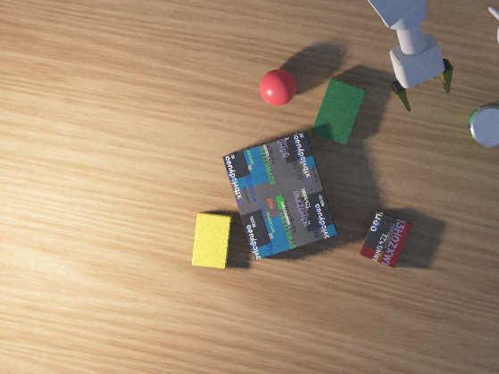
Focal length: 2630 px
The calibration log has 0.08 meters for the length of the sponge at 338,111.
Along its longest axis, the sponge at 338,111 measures 0.08 meters.
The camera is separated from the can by 3.56 meters.
